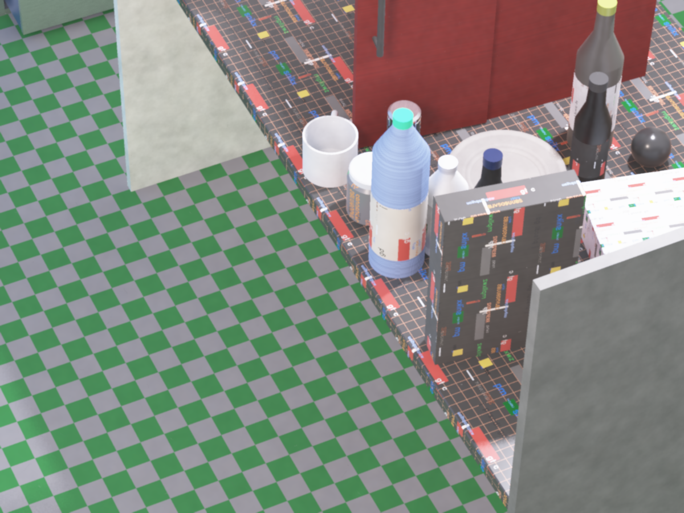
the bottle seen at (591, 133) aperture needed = 0.06 m
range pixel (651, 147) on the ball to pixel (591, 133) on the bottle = 0.15 m
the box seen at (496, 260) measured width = 0.23 m
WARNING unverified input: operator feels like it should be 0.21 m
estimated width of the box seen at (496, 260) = 0.23 m
